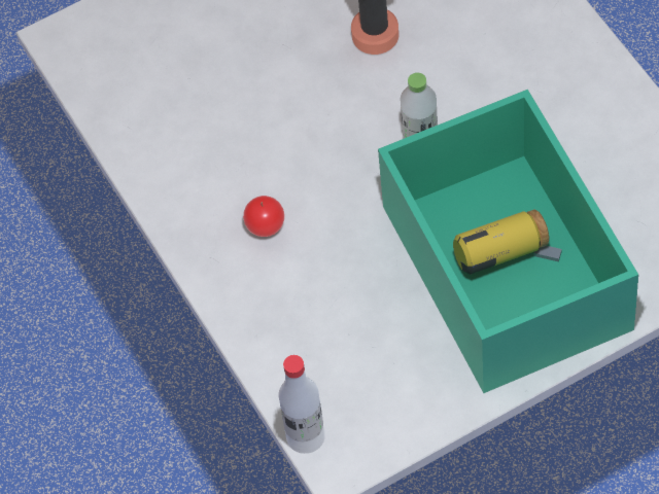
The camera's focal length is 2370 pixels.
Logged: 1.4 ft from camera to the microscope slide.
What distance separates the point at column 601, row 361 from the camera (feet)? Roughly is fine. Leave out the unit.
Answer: 12
